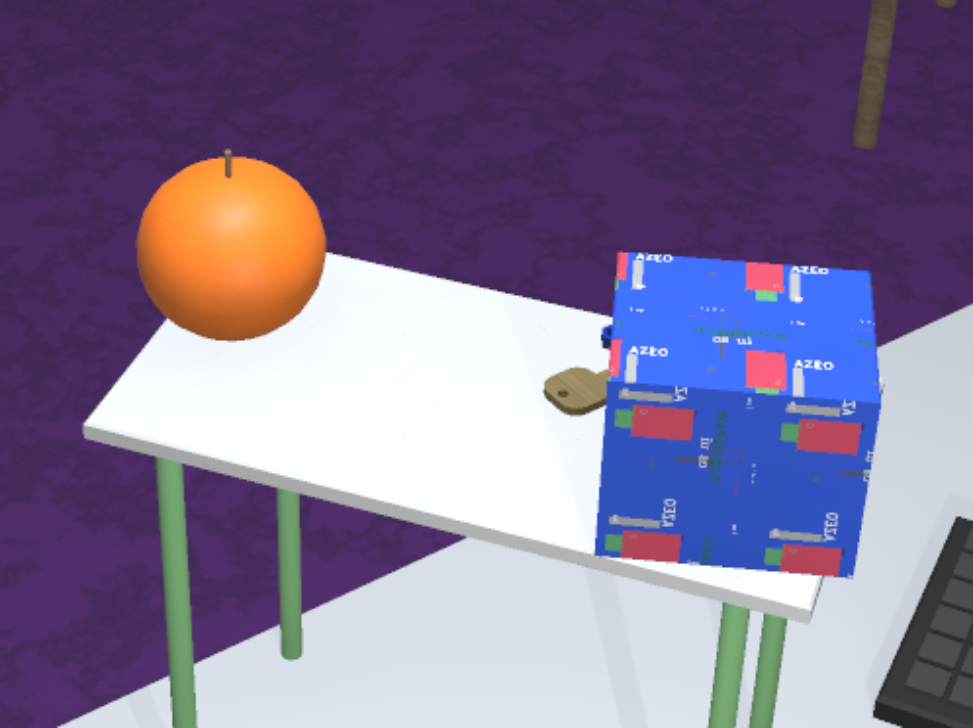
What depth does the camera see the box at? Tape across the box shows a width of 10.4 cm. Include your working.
Actual size = 10.4 cm (your figure)
Edge pixels: (605, 404), (877, 426)
Size in pixels = √((877 − 605)² + (426 − 404)²) = 273 px
Focal length ≈ 2240 px
Depth = focal length × actual size / size in pixels = 2240 × 10.4 / 273 = 85.3 cm
